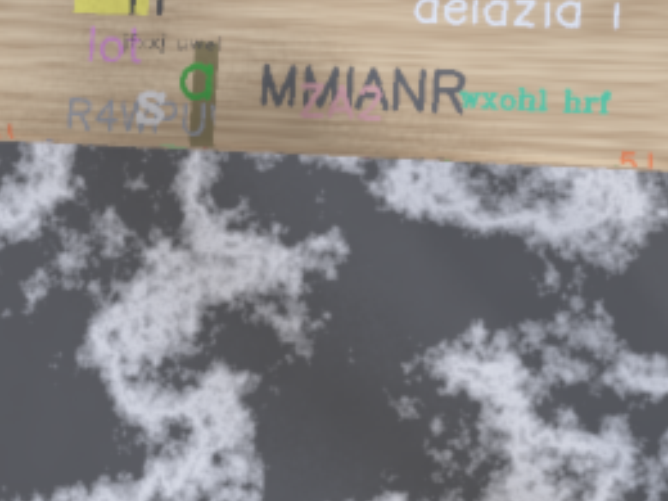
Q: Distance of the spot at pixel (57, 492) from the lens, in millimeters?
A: 1128 millimetres.
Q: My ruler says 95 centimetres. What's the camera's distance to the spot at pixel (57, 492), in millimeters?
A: 950 millimetres.
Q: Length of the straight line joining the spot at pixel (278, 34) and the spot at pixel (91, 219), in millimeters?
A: 636 millimetres.
